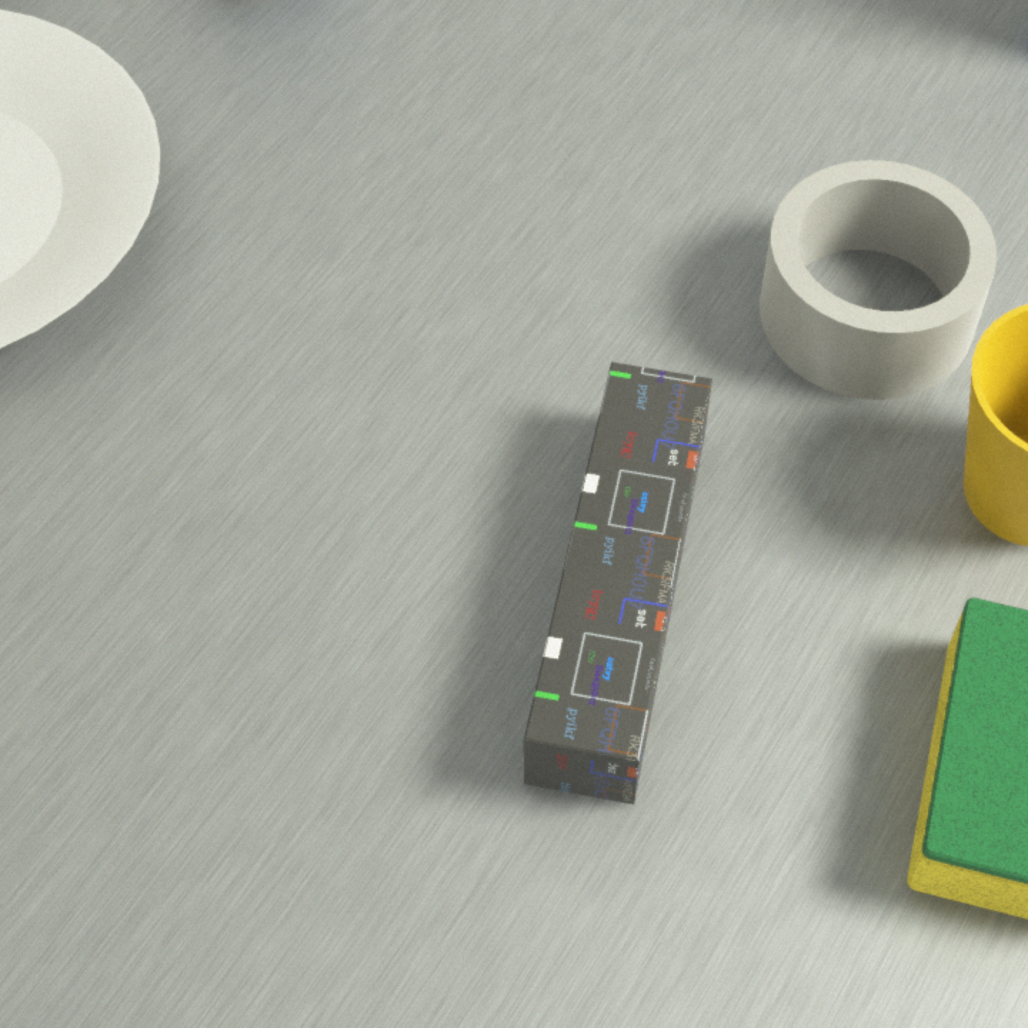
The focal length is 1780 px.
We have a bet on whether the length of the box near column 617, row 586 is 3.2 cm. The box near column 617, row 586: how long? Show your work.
Depth: about 71.4 cm
Edges: (574, 793), (656, 370)
Size in the image = sqrt((656 - 574)^2 + (793 - 370)^2) = 431 px
True size = depth * size in the image / focal length = 71.4 * 431 / 1780 = 17.3 cm
